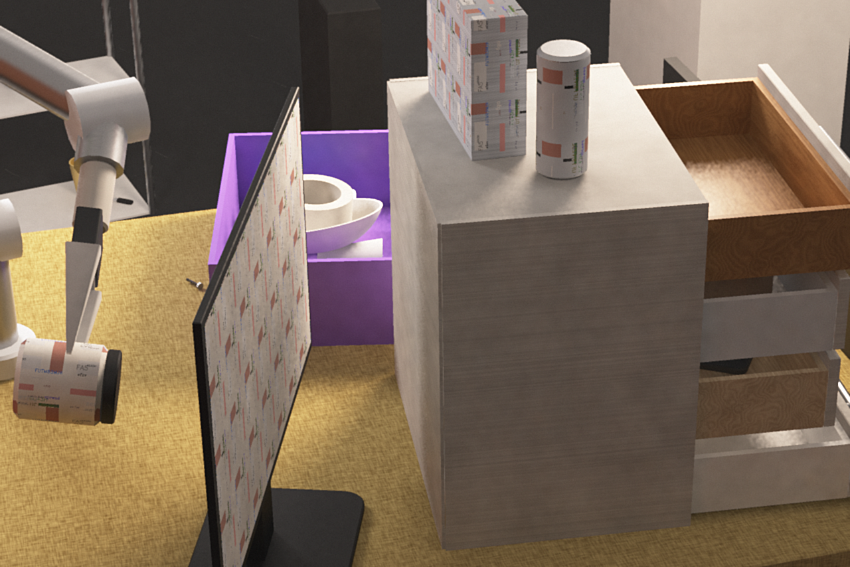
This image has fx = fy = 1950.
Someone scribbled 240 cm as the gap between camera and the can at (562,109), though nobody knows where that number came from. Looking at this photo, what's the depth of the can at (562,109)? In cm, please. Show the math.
Real size ≈ 5.2 cm
Edges: (536, 109), (588, 110)
Size in pixels = √((588 − 536)² + (110 − 109)²) = 52 px
Depth = focal length × real size ÷ size in pixels = 1950 × 5.2 ÷ 52 = 195.0 cm
